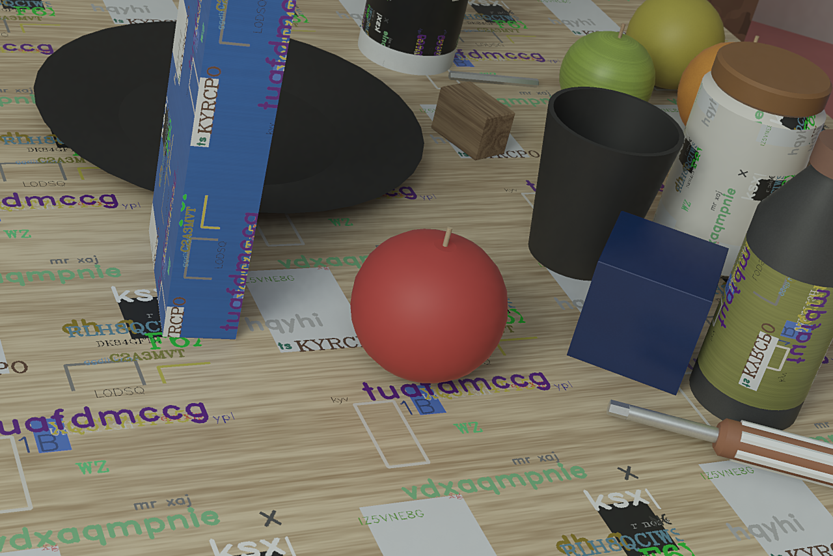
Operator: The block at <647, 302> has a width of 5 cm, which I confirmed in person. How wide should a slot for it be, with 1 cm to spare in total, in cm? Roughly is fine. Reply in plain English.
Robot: Going by the figure you gave, it's 6 cm.
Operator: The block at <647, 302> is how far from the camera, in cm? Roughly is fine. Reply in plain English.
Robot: Measured from the camera, the block at <647, 302> is 62 cm away.
